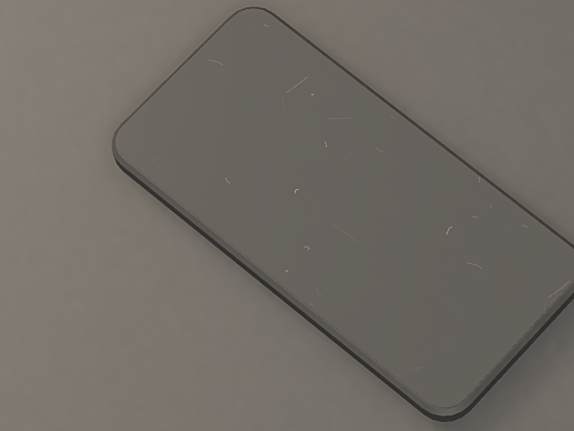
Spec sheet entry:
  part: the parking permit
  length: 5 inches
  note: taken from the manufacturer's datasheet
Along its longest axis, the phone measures 6 inches.
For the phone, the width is 3 inches.
